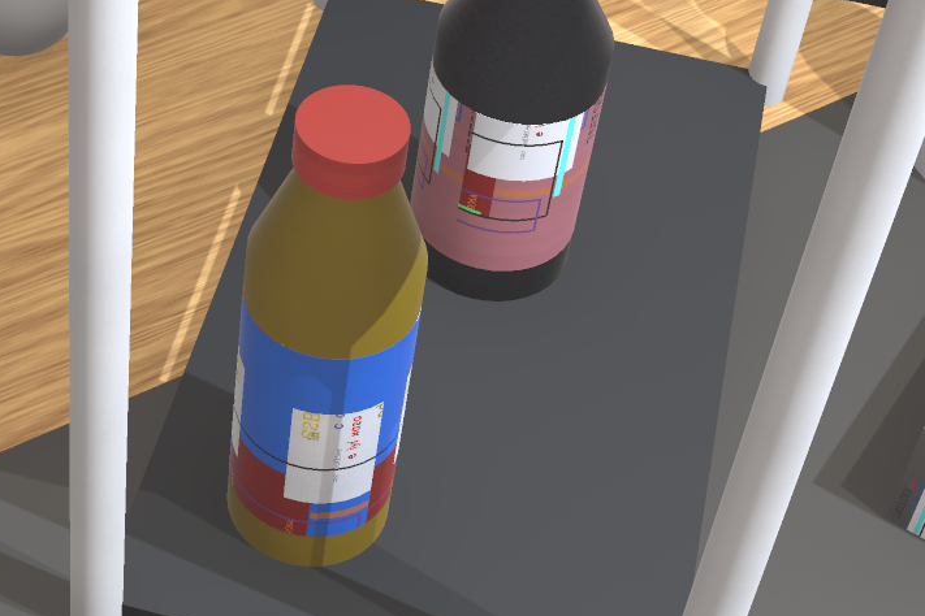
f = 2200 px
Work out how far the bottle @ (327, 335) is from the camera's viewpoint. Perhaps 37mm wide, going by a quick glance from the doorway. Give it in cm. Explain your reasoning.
Physical size ≈ 4.9 cm
Edges: (241, 313), (416, 338)
Apparent size = sqrt((416 - 241)^2 + (338 - 313)^2) = 177 px
Depth = focal length * physical size / apparent size = 2200 * 4.9 / 177 = 60.9 cm
